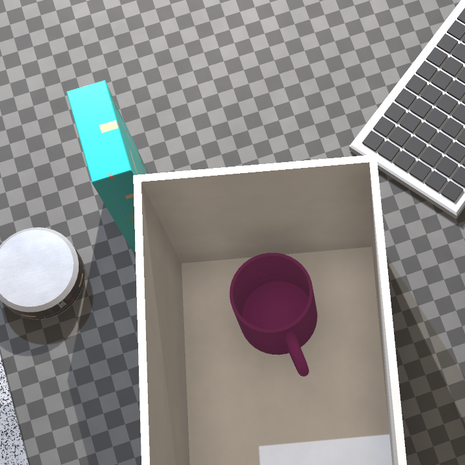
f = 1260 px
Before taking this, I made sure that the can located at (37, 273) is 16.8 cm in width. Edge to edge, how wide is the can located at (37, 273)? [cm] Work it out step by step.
Real size = 16.8 cm (given)
There's nothing to calculate: the width is 16.8 cm.
